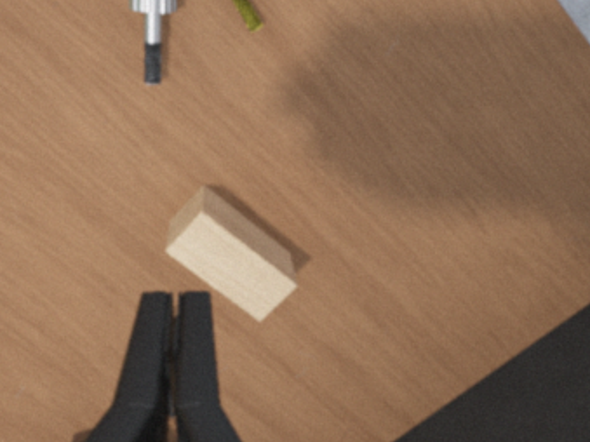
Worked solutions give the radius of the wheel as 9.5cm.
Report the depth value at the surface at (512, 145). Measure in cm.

34.8cm

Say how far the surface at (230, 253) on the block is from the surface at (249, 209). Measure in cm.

4.2cm

